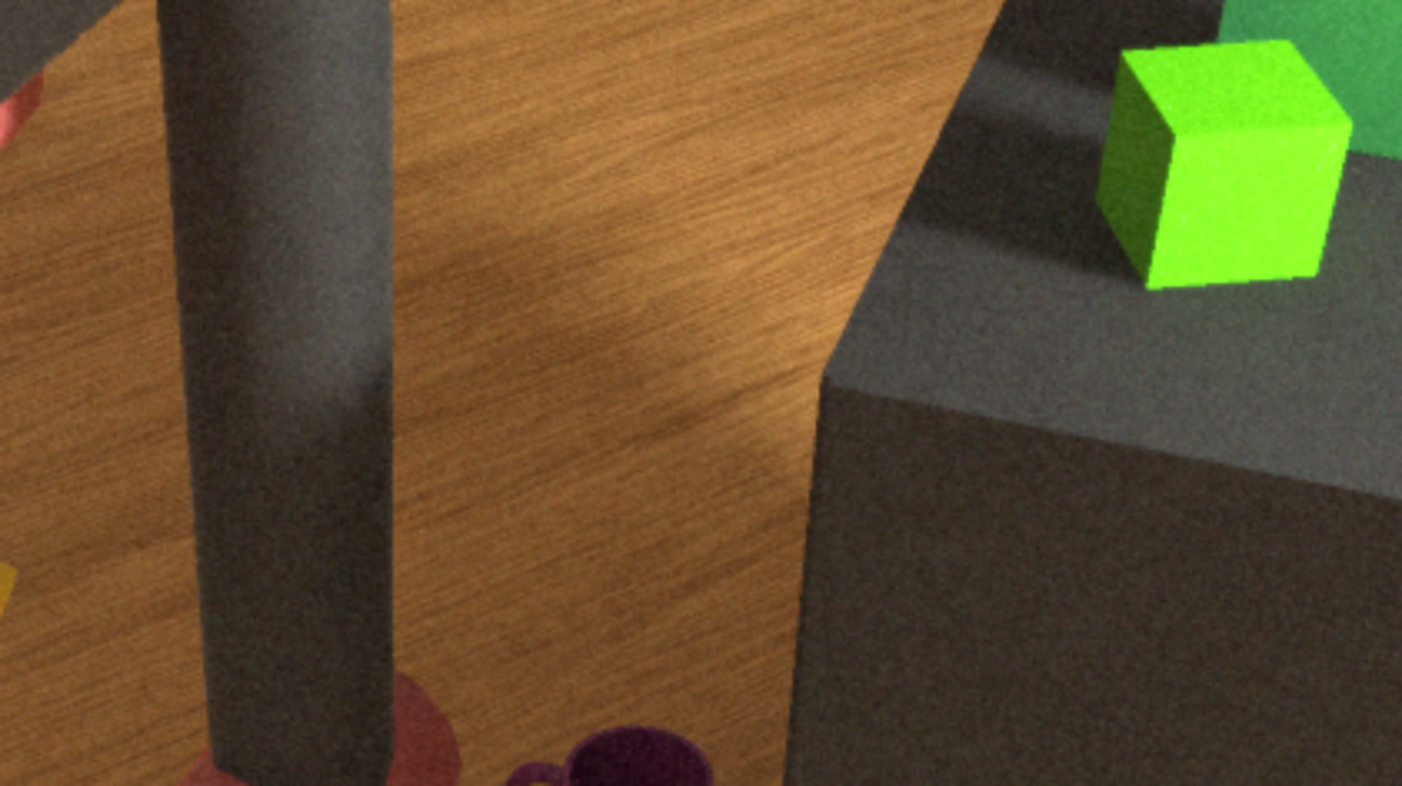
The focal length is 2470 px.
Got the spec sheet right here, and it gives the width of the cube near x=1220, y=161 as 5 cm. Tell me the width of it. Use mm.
50 millimetres wide.
